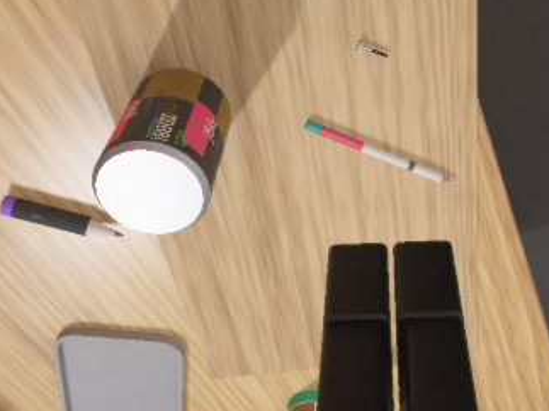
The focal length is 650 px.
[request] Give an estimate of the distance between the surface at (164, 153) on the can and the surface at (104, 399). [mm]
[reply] Around 432 mm.
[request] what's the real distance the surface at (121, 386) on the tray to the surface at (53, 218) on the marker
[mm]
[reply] Around 241 mm.
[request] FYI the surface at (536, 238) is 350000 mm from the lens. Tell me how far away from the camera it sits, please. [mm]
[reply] 350000 mm can't be right. It looks like about 1450 mm.
